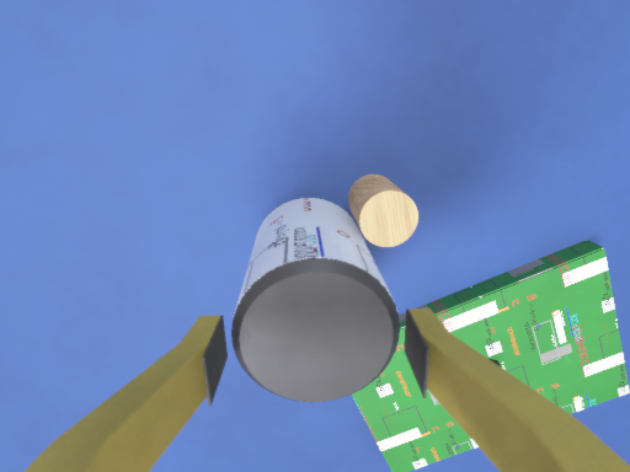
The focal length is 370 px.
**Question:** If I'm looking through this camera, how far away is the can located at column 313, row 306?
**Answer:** It's about 6 inches away.

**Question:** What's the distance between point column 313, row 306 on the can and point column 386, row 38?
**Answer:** Somewhere around 6.5 inches.

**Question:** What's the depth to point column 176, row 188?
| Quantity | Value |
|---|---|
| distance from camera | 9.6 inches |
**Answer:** 9.6 inches.

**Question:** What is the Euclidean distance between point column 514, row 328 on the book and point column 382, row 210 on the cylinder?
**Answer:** It comes to 6.1 inches.

